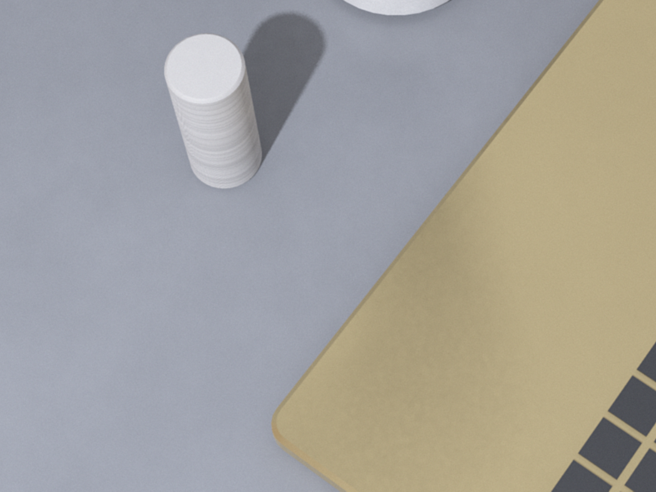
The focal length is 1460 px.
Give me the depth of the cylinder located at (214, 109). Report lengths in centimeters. 50.7 centimetres
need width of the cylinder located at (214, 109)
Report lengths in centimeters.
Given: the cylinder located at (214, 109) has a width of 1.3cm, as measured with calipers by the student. 1.3 centimetres
